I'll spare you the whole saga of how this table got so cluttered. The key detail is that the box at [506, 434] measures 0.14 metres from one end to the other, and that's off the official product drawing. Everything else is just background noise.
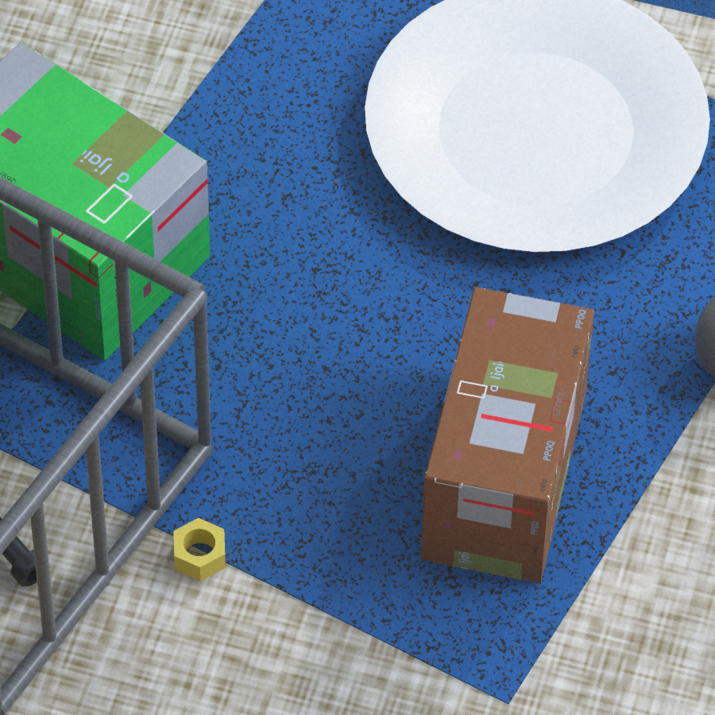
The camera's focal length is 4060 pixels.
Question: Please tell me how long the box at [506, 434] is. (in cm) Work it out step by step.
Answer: Actual span = 14.0 cm (your figure)
So the length is 14.0 cm.
